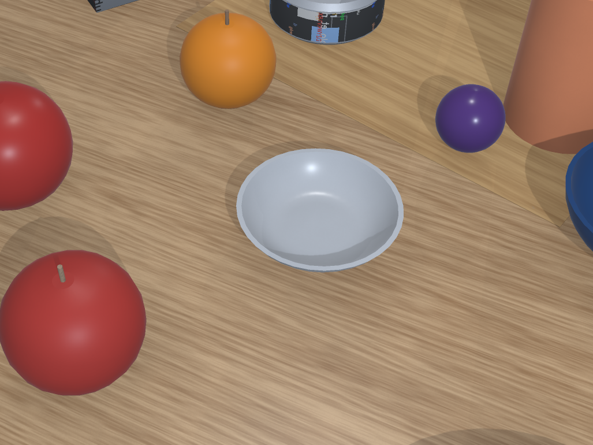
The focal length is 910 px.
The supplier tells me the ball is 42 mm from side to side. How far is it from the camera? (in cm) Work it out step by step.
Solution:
True size ~ 4.2 cm, as given
Edges: (445, 143), (495, 93)
Apparent size = sqrt((495 - 445)**2 + (143 - 93)**2) = 71 px
Depth = focal length * true size / apparent size = 910 * 4.2 / 71 = 53.8 cm
